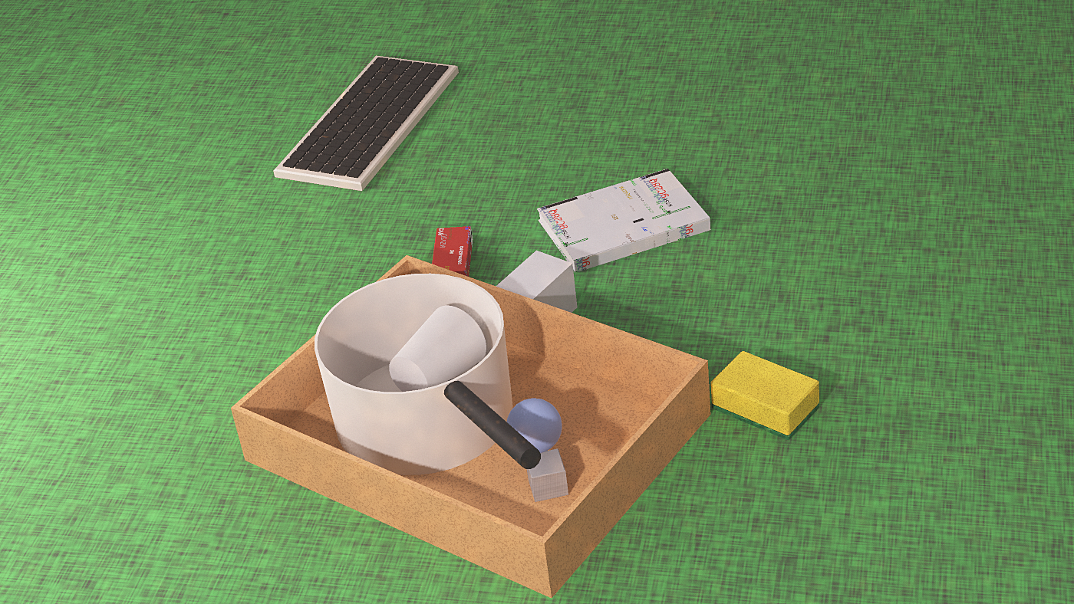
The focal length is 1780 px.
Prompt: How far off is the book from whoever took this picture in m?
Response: roughly 2.15 metres

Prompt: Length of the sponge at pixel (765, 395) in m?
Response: roughly 0.11 metres

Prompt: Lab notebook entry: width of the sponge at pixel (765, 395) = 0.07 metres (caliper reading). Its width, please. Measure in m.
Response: 0.07 metres

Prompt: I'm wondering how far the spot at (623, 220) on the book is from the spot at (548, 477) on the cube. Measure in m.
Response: roughly 0.47 metres

